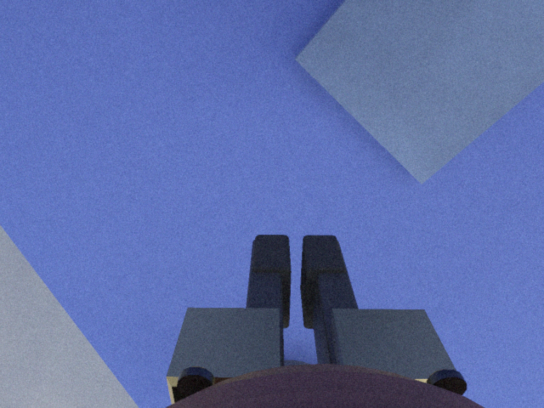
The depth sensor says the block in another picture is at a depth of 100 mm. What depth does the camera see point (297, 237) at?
230 mm.

